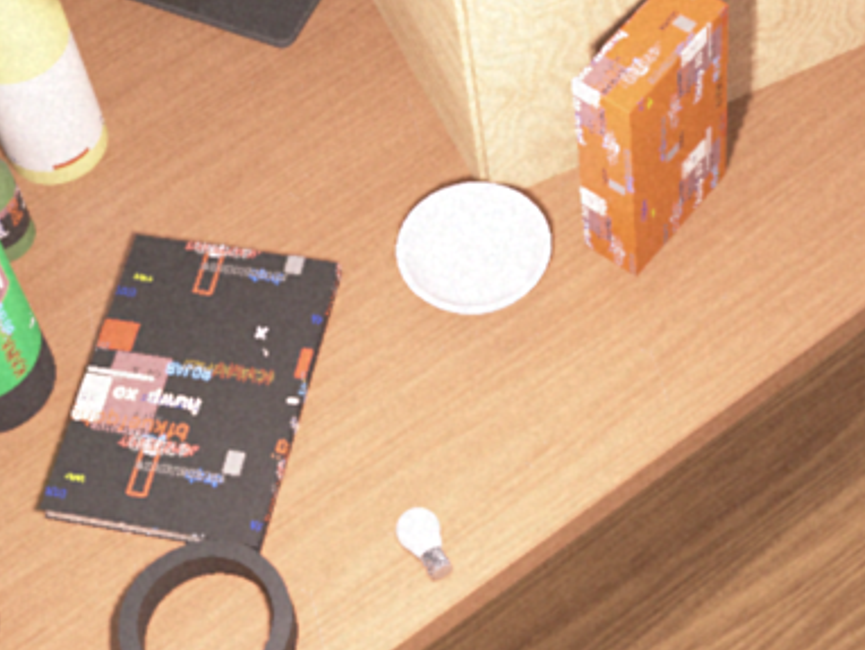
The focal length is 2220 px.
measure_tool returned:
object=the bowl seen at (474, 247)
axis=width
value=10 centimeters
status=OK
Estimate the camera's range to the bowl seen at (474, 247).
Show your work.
True size: about 10.0 cm, as given
Opposite edges: (399, 249), (549, 249)
Size in pixels = 549 - 399 = 150 px
Depth = focal length * true size / size in pixels = 2220 * 10.0 / 150 = 148.0 cm
